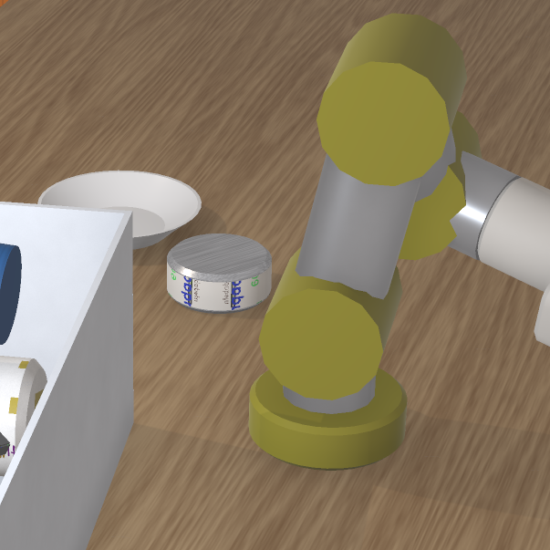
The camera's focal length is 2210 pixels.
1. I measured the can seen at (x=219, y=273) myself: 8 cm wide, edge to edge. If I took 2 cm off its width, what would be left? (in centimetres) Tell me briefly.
Going by the figure you gave, it's 6 cm.
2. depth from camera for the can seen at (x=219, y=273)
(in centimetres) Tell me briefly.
It's 169 cm away.
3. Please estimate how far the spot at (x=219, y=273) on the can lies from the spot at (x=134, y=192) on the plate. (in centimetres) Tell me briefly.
Straight line: 21 cm.
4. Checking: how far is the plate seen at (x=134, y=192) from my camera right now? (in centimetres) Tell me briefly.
It's 187 cm away.
